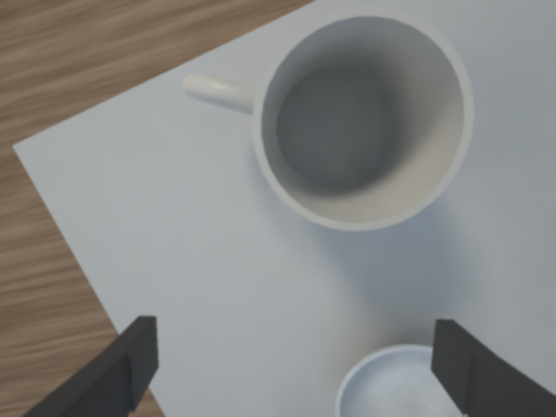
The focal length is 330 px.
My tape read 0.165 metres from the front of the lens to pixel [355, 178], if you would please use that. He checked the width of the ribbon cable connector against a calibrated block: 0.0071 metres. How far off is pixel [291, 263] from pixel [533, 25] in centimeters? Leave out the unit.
16

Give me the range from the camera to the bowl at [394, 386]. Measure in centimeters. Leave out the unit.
19.1

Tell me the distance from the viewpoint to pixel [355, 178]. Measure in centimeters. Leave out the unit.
16.5

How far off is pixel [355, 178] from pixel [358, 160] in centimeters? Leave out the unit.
0.9

